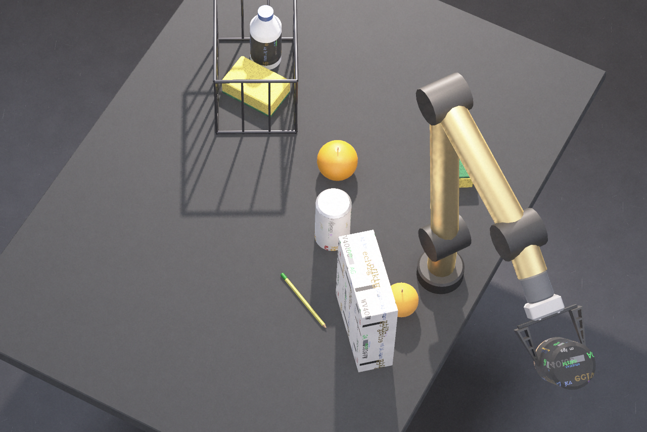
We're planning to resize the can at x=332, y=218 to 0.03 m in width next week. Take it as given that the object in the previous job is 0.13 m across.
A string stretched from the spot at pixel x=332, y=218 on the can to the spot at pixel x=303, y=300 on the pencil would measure 0.16 m.
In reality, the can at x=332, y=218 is 0.07 m wide.
